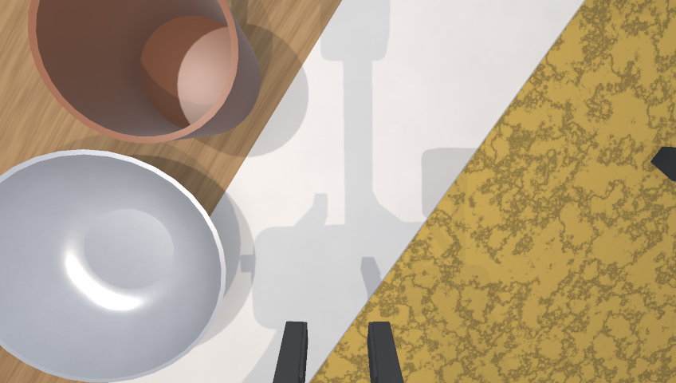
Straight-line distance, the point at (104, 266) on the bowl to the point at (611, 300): 1626 mm.
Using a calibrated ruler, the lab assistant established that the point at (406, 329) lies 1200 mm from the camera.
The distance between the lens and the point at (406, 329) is 1200 mm.
